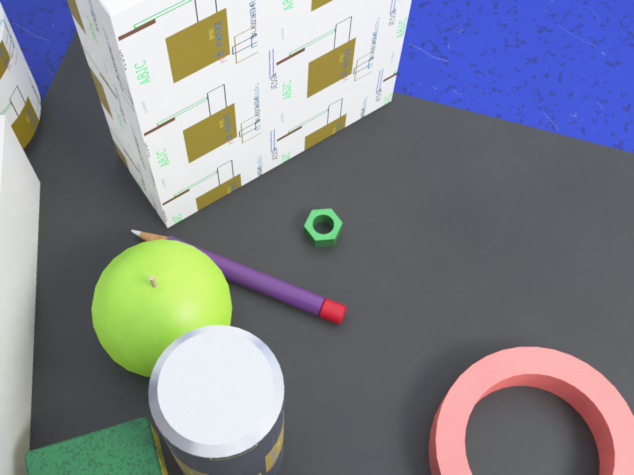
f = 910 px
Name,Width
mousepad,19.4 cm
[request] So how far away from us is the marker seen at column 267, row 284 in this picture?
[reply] 50.3 cm, roughly.
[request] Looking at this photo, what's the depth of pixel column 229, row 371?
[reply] 35.6 cm, roughly.
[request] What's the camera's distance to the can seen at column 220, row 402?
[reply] 35.1 cm, roughly.
